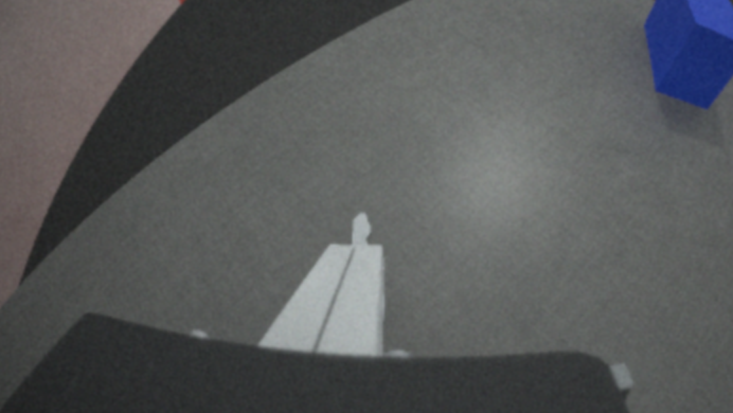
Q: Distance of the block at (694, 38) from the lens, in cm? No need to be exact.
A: 14 cm
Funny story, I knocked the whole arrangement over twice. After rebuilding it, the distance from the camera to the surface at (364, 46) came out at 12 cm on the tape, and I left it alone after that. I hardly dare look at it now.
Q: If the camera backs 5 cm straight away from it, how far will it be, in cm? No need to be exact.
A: 17 cm
